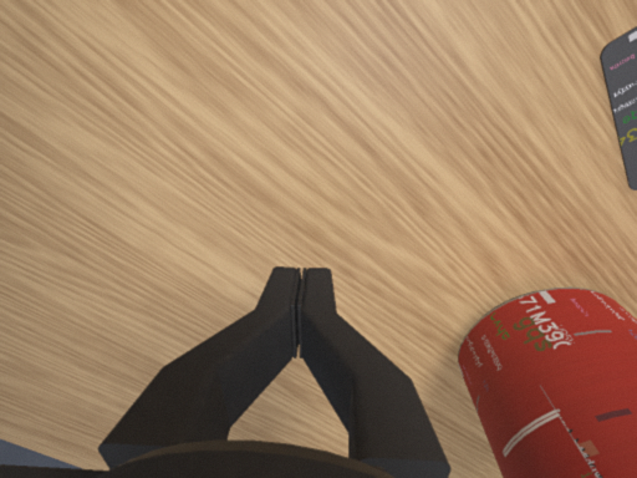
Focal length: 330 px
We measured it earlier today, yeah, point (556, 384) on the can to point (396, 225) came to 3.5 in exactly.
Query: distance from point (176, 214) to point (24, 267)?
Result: 3.7 in
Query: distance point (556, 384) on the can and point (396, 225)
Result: 3.5 in
